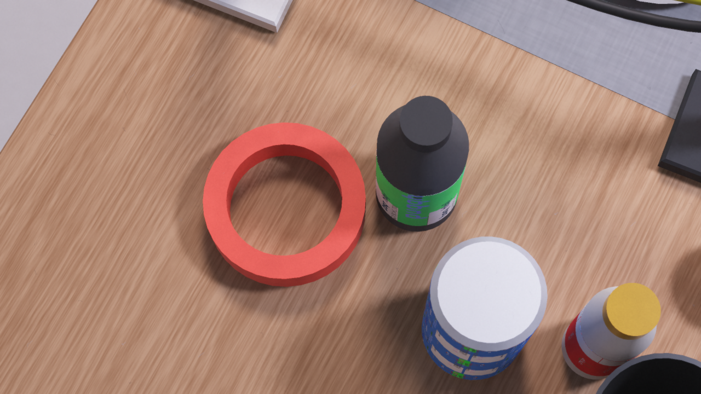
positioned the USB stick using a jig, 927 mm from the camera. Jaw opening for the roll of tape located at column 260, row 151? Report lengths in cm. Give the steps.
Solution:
Distance from the camera ≈ 82.4 cm
Endpoints: (212, 238), (359, 169)
Apparent size = sqrt((359 - 212)^2 + (238 - 169)^2) = 162 px
Focal length ≈ 1260 px
Actual size = distance from the camera * apparent size / focal length = 82.4 * 162 / 1260 = 10.6 cm
